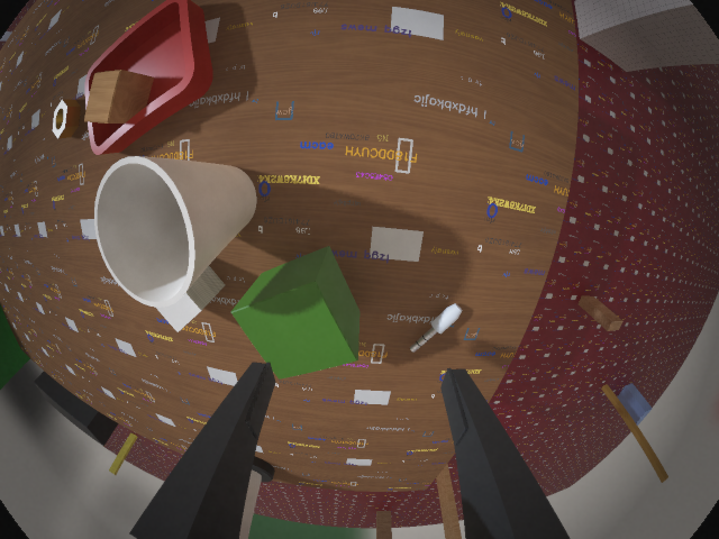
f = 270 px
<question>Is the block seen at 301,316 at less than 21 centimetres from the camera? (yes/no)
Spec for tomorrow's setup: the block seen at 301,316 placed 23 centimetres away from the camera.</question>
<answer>Yes.</answer>
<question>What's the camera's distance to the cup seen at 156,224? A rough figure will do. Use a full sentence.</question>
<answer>Relative to the camera, the cup seen at 156,224 sits at a depth of 13 centimetres.</answer>
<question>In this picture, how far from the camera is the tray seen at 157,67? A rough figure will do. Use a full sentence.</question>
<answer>The tray seen at 157,67 has a depth from the camera of 13 centimetres.</answer>
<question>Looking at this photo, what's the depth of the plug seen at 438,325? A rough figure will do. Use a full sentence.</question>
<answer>The plug seen at 438,325 sits 20 centimetres from the camera.</answer>
